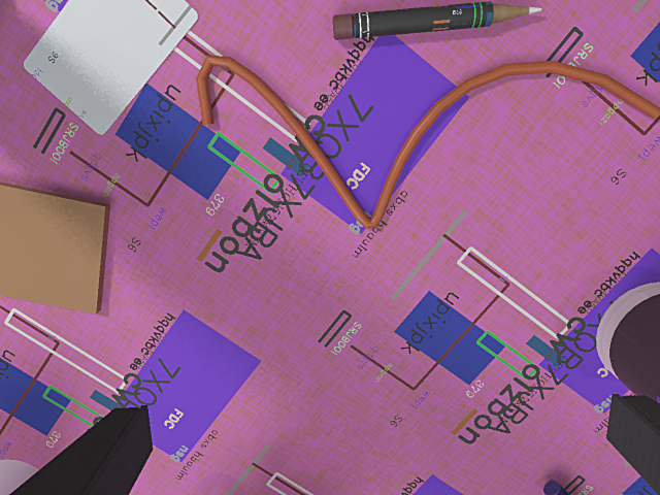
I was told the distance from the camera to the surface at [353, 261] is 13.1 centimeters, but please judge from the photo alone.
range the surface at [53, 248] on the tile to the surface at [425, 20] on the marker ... 24.1 centimeters
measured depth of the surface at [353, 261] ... 28.3 centimeters
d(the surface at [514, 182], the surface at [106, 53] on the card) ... 23.4 centimeters
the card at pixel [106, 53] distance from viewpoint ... 25.3 centimeters
